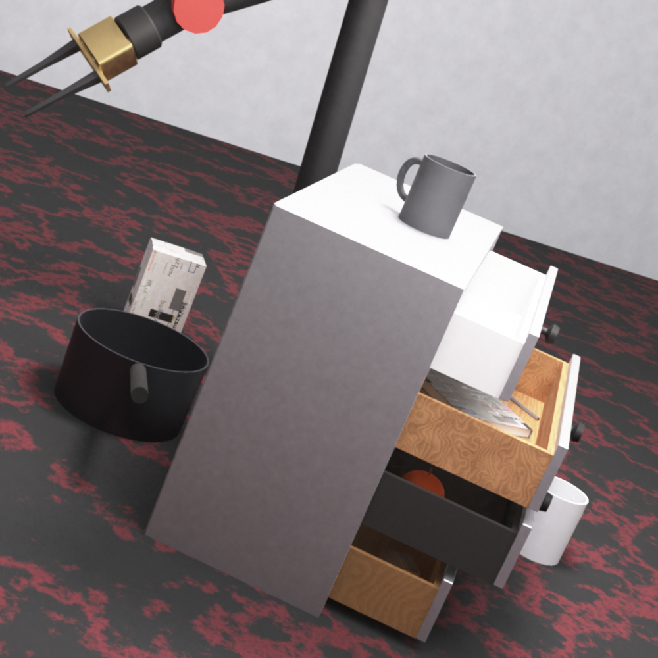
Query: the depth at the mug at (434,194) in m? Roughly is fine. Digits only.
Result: 1.7
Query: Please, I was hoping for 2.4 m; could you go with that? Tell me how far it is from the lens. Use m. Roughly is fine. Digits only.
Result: 1.7
